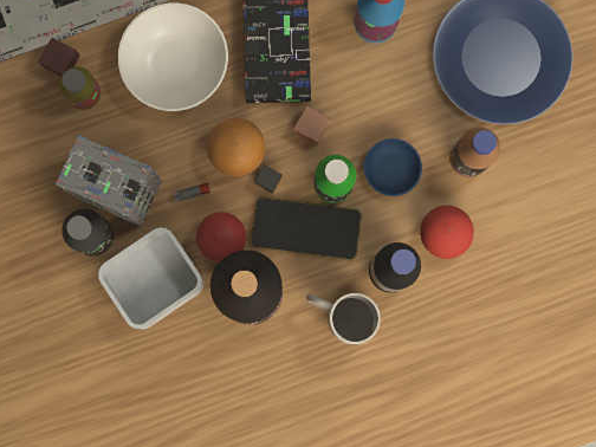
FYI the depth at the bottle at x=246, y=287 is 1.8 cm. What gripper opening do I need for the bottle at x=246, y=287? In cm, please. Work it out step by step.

1.8 cm can't be right, so I'll go by the picture.
Depth ~ 176.9 cm
Endpoints: (211, 287), (282, 287)
Span in the image = 282 - 211 = 71 px
Focal length ~ 1460 px
Real span = depth * span in the image / focal length = 176.9 * 71 / 1460 = 8.6 cm
